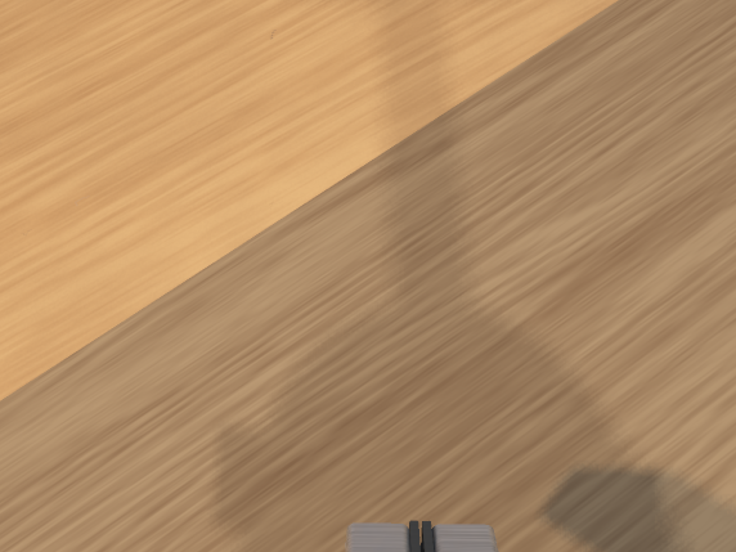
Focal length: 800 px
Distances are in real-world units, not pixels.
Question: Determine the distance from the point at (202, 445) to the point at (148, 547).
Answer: 2.9 cm

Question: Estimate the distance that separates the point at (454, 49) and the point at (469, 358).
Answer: 11 cm

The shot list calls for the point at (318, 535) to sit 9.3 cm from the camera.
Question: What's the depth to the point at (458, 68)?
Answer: 26.5 cm

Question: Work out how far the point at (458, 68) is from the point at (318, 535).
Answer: 15.4 cm

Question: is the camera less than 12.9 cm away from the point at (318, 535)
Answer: no

